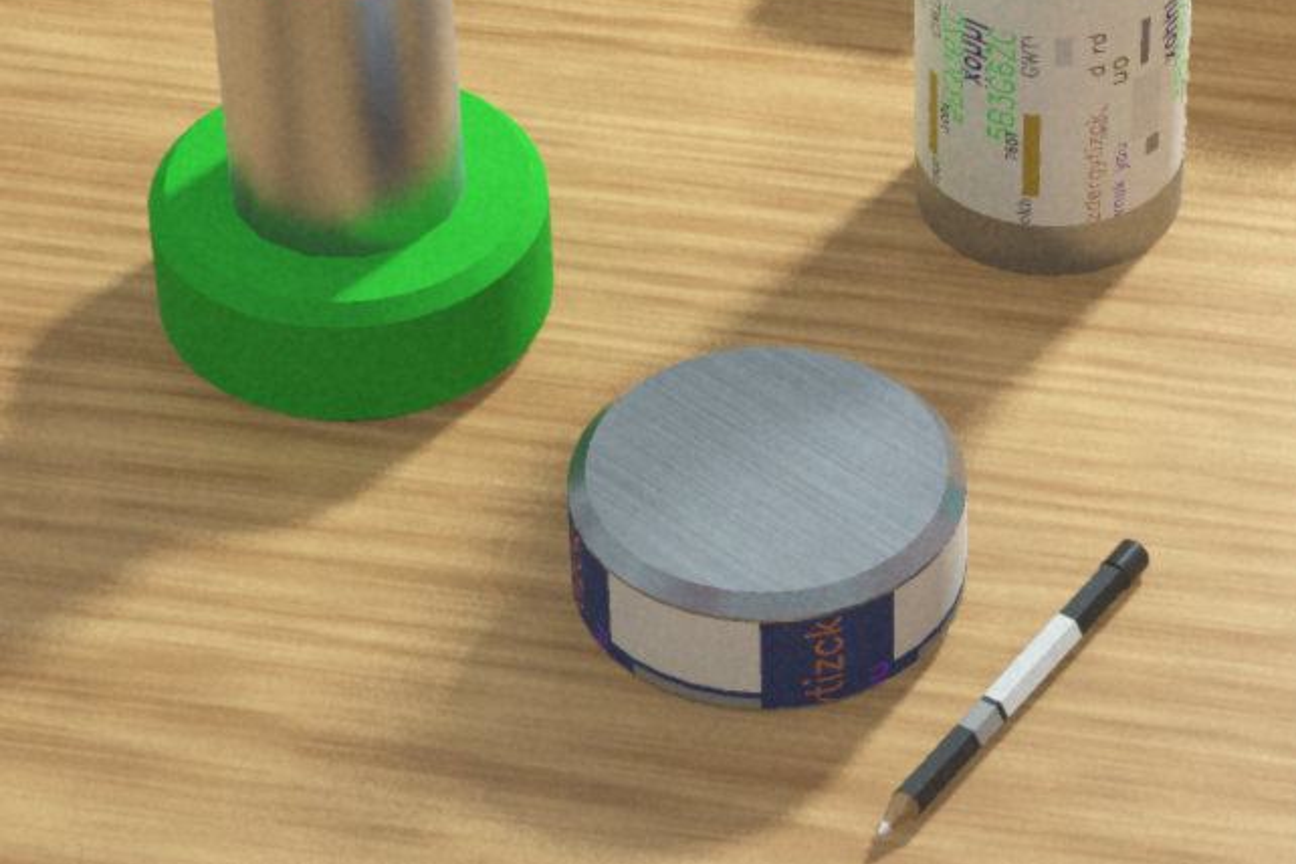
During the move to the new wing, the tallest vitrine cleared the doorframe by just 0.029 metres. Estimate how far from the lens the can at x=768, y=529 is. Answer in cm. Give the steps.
Physical span ≈ 8.3 cm
Edges: (570, 529), (965, 529)
Span in pixels = 965 - 570 = 395 px
Focal length ≈ 5860 px
Distance from the camera = focal length · physical span / span in pixels = 5860 · 8.3 / 395 = 123.1 cm
